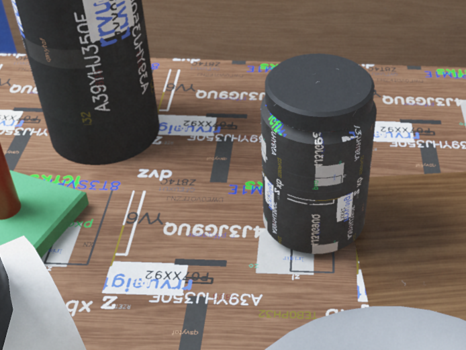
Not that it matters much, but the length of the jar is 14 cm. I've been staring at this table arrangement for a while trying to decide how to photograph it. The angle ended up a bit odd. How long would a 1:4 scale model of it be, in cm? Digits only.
3.5
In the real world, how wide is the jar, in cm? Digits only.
7.3
